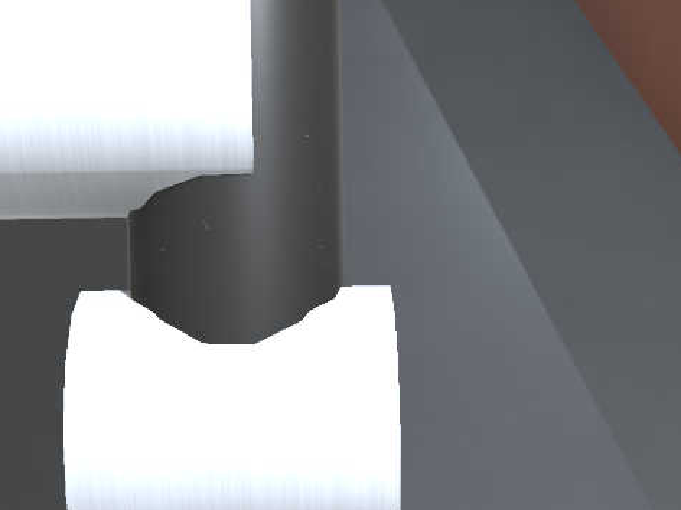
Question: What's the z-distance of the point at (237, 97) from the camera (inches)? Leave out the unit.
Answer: 13.4

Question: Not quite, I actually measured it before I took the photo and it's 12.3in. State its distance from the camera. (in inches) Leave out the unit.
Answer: 12.3

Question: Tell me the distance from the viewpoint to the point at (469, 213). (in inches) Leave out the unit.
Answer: 24.3

